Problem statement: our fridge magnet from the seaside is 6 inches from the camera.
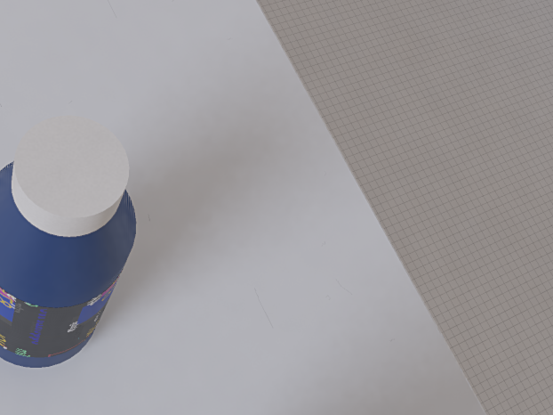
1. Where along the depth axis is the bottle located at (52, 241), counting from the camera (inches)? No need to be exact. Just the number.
10
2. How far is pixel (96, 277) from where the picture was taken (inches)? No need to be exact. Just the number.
11
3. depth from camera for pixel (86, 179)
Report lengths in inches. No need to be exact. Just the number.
10
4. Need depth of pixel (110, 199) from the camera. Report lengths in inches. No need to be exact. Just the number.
10
